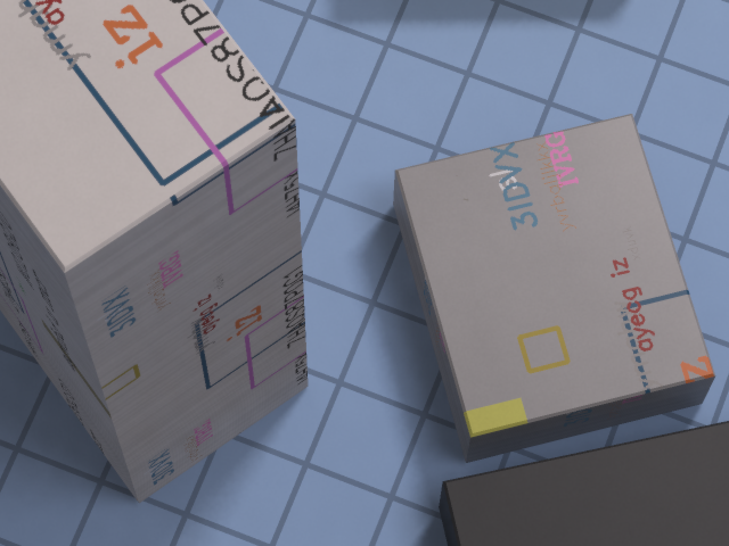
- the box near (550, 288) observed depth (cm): 72.8
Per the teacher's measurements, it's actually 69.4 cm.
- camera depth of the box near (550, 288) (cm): 69.4
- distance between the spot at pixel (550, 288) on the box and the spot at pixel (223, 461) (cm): 10.4
